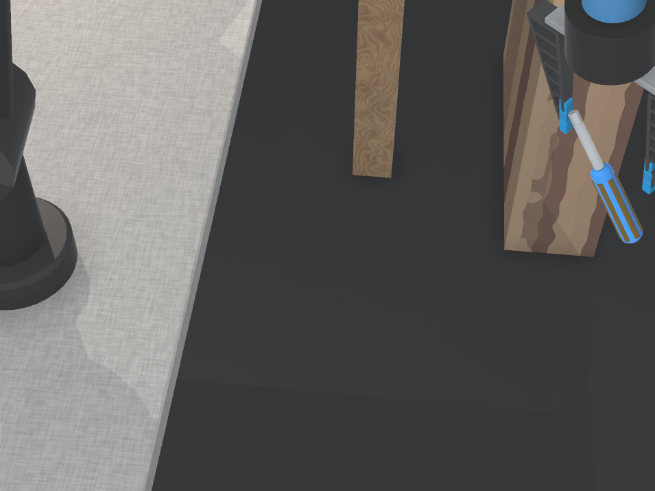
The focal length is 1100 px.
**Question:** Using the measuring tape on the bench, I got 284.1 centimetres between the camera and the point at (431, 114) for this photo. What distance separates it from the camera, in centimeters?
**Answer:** 284.1 centimetres

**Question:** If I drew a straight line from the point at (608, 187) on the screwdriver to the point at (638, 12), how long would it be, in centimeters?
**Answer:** About 25.2 centimetres

